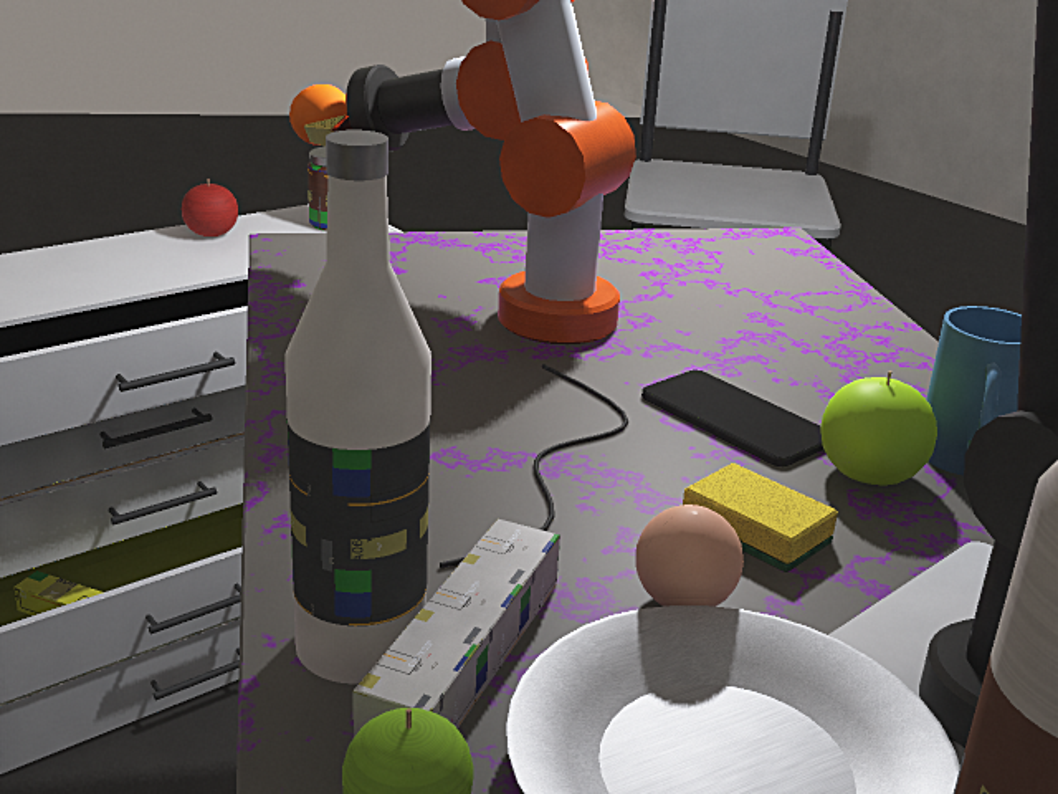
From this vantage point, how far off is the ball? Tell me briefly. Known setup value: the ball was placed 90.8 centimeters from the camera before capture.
90.8 centimeters from the camera.

